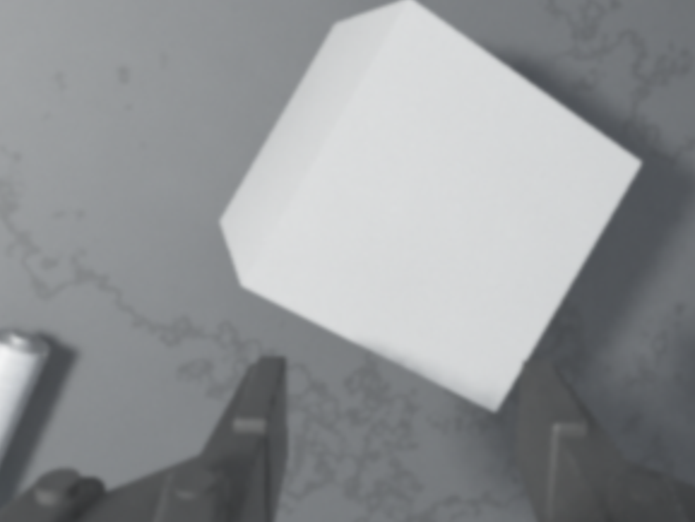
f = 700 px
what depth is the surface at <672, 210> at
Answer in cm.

22.2 centimeters

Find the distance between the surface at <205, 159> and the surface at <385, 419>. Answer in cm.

9.5 centimeters

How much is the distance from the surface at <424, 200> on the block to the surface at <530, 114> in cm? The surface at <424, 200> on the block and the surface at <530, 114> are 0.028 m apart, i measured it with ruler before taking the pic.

2.8 centimeters

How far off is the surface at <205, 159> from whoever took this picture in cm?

18.5 centimeters

